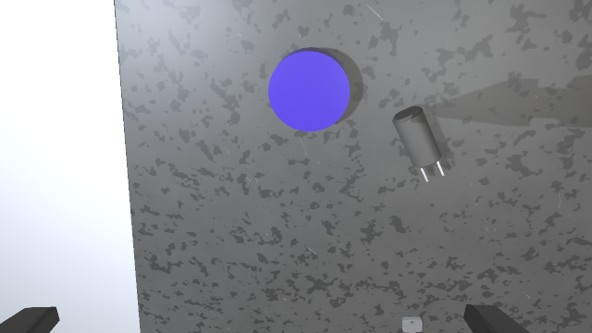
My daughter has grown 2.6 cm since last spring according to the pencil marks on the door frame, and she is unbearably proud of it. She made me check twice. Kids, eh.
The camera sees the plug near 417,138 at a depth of 24.5 cm.
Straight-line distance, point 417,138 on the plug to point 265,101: 11.8 cm.
